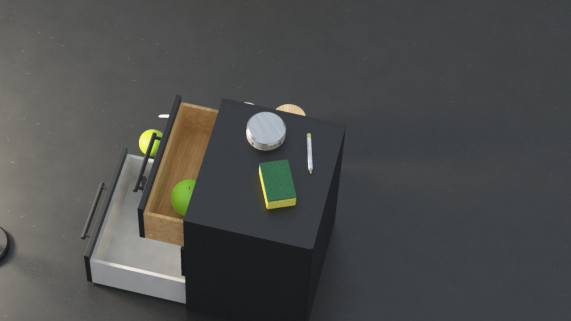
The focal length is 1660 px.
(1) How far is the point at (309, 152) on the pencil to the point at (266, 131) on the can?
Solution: Going straight from the point at (309, 152) on the pencil to the point at (266, 131) on the can covers 0.11 metres.
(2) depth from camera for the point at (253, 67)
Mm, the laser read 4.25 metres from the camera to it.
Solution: The point at (253, 67) sits 4.25 metres from the camera.
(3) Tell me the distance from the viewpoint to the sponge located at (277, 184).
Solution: The sponge located at (277, 184) has a depth from the camera of 3.54 metres.
